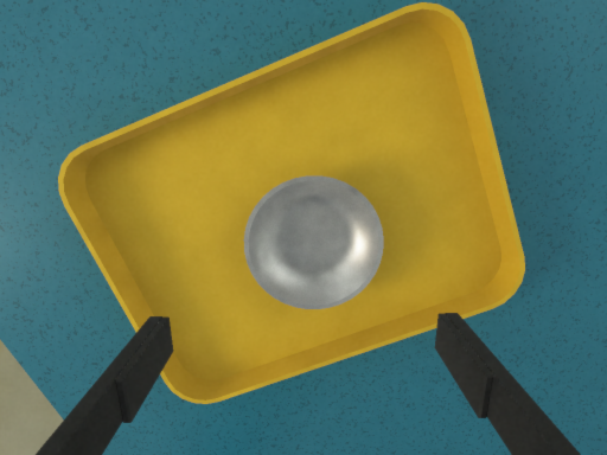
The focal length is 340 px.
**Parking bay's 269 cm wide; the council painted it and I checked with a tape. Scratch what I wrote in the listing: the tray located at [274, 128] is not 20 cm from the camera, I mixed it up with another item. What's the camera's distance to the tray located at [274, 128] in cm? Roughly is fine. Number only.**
22

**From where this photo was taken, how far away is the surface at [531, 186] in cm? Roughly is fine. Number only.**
23

